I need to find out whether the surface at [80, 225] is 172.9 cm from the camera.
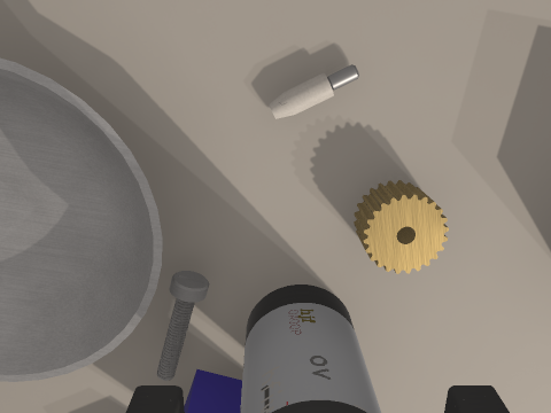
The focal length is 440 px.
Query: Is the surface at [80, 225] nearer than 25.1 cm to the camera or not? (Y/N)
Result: Y
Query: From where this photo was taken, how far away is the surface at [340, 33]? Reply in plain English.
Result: Looks like 15.9 cm.
